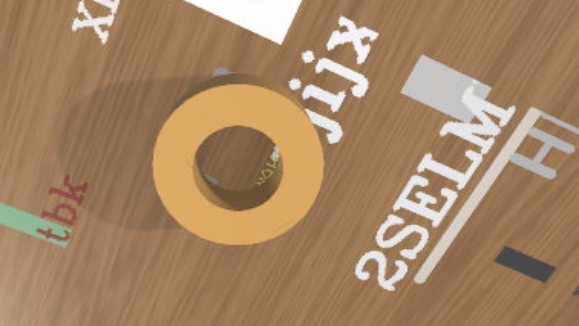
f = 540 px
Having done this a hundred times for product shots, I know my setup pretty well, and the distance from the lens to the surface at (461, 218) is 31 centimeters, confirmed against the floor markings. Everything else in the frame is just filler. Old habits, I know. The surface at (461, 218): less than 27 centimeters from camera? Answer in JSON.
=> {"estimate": false}
